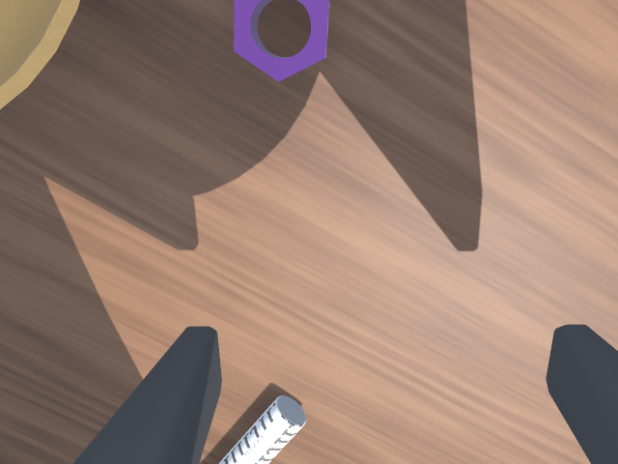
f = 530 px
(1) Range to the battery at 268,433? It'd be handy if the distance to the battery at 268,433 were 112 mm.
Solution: ~145 mm
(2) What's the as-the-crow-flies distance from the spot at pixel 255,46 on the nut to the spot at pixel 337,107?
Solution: ~24 mm
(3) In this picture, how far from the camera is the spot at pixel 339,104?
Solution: ~125 mm
